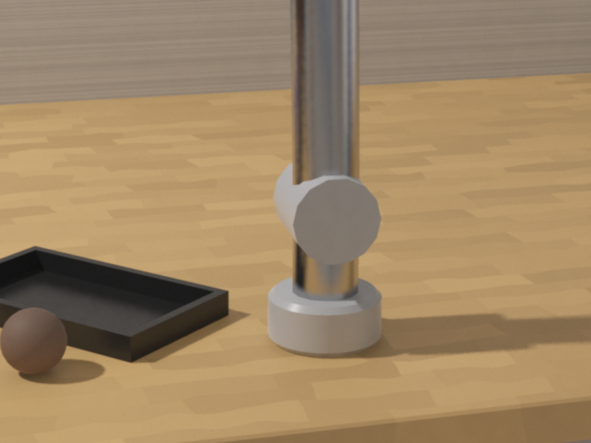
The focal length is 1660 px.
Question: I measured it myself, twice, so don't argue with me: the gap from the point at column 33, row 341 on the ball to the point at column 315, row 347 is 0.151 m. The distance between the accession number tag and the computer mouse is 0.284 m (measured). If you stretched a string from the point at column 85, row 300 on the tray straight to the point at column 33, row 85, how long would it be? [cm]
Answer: 53.5 cm

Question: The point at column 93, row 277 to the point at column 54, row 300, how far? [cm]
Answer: It comes to 3.8 cm.

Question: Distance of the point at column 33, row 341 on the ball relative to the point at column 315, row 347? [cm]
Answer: It comes to 15.1 cm.

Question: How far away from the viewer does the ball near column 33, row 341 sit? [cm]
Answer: The camera is 85.7 cm from the ball near column 33, row 341.

